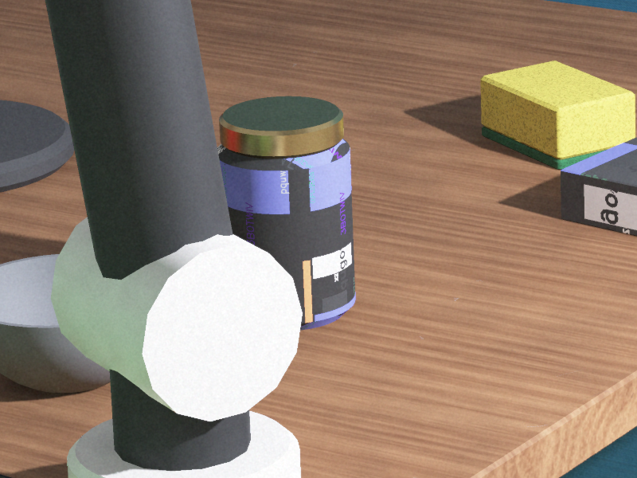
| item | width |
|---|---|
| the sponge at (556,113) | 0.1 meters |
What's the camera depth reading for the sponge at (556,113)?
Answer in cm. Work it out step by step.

True size = 10.0 cm (as stated)
Endpoints: (480, 84), (624, 142)
Size in the image = sqrt((624 - 480)^2 + (142 - 84)^2) = 155 px
Focal length ≈ 3830 px
Distance from the camera = focal length * true size / size in the image = 3830 * 10.0 / 155 = 247.1 cm
